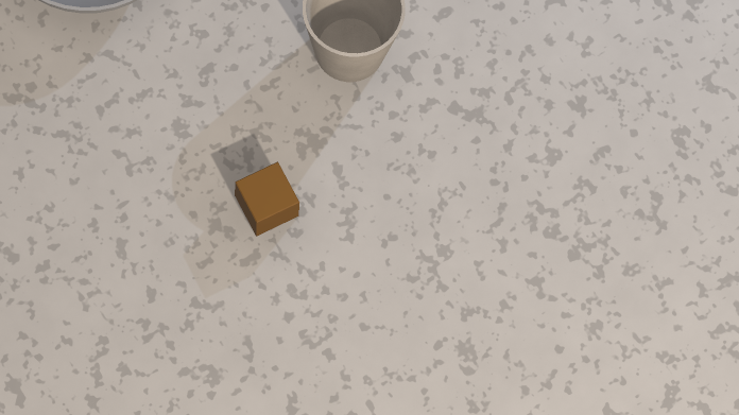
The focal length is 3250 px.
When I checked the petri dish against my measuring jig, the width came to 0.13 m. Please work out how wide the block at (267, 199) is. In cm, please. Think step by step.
Distance: about 270.4 cm
Edges: (242, 211), (291, 186)
Apparent span = sqrt((291 - 242)^2 + (211 - 186)^2) = 55 px
Physical span = distance * apparent span / focal length = 270.4 * 55 / 3250 = 4.6 cm
